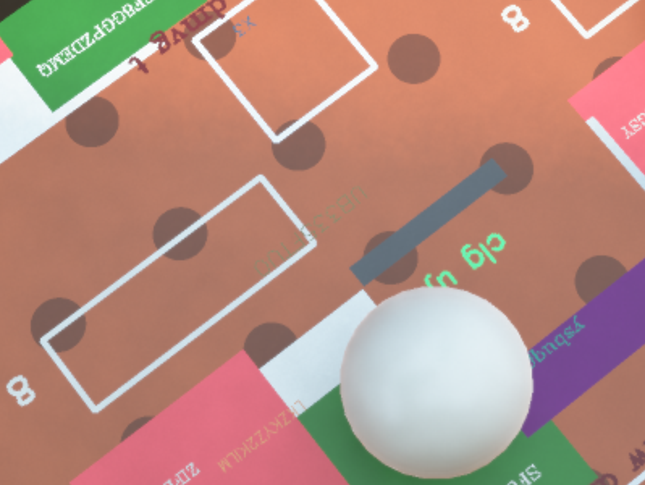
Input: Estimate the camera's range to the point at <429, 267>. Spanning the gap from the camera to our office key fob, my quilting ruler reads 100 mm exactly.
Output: It's 456 mm away.
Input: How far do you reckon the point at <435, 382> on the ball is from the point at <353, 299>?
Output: That's roughly 70 mm.
